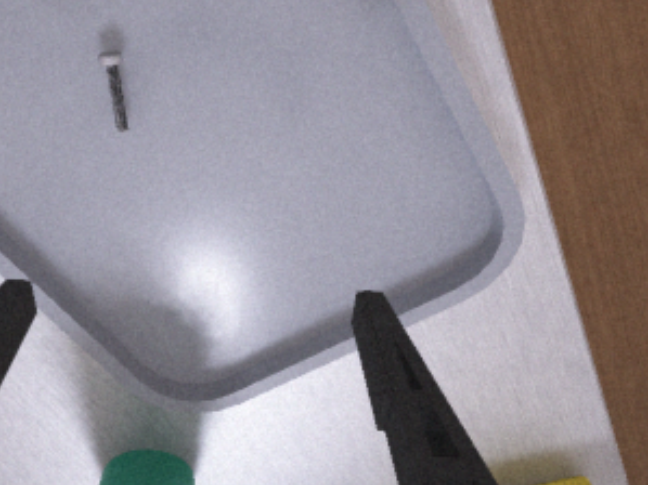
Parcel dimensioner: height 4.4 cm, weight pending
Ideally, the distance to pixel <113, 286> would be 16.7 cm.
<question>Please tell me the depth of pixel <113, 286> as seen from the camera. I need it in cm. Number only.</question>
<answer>19.8</answer>
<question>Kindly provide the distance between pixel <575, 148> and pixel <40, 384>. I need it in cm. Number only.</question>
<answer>96.5</answer>
